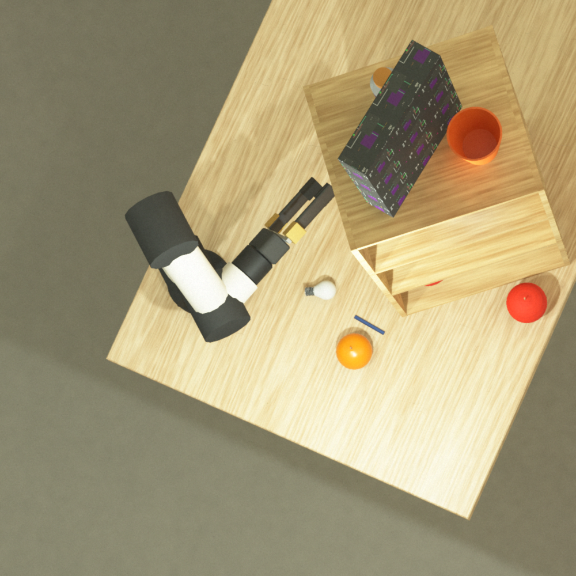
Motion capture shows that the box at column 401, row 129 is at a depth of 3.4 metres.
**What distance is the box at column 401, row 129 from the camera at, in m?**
3.4

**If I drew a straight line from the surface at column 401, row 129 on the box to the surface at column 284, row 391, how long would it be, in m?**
0.9

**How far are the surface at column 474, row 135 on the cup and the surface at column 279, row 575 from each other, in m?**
1.6

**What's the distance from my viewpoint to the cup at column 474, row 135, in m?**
3.6

